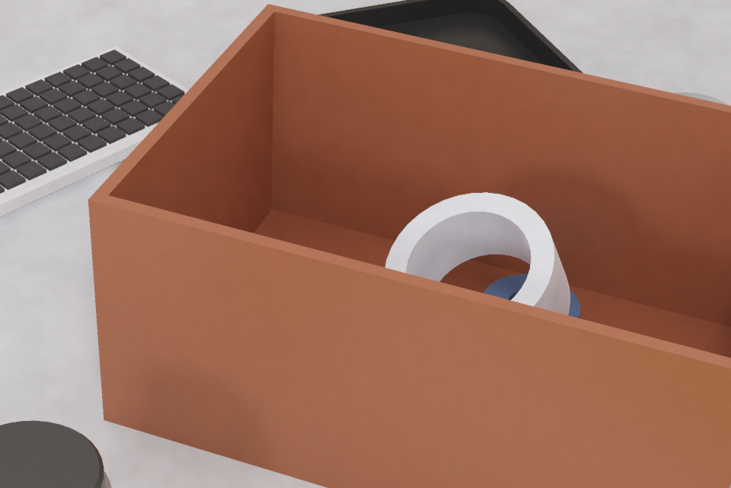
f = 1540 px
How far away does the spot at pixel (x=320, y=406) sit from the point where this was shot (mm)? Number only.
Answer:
899
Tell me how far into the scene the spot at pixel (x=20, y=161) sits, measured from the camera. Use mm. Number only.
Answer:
1172
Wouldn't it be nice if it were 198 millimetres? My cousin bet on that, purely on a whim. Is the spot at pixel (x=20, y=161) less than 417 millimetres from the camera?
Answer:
No.
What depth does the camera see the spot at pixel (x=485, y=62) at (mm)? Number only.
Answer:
1027
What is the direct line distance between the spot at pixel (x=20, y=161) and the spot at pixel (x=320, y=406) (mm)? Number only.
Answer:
395
